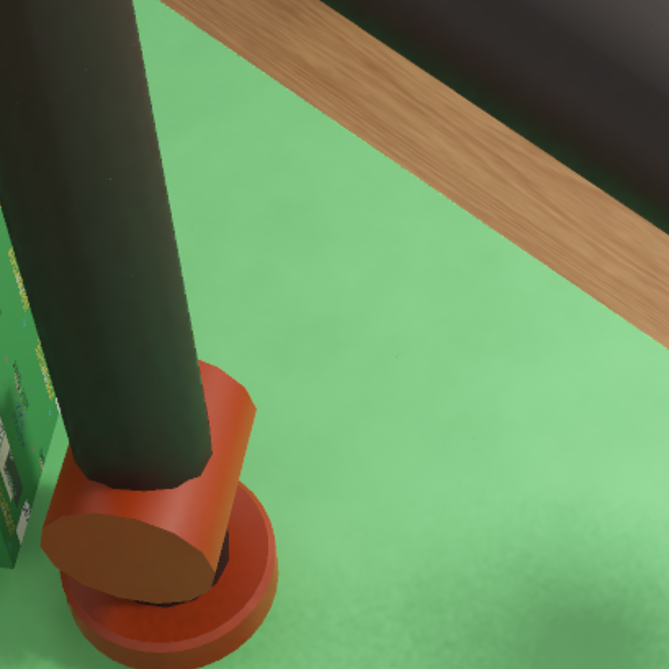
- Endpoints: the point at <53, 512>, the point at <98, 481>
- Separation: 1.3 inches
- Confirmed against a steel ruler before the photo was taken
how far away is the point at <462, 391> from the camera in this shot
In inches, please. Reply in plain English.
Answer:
That's 49.9 inches.
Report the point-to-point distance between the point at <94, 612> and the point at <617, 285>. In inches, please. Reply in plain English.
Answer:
Straight line: 52.1 inches.
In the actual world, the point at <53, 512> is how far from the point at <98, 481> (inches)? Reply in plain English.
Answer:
Straight line: 1.3 inches.
